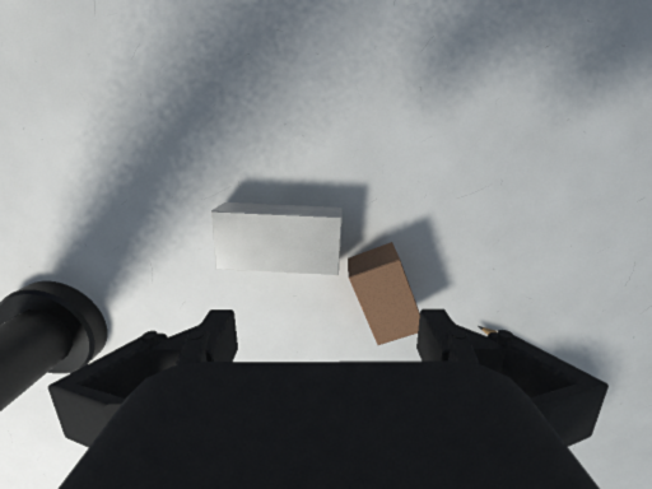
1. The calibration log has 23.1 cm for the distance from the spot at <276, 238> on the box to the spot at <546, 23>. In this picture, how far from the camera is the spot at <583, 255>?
Around 26.4 cm.
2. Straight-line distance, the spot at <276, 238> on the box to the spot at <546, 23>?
23.1 cm.
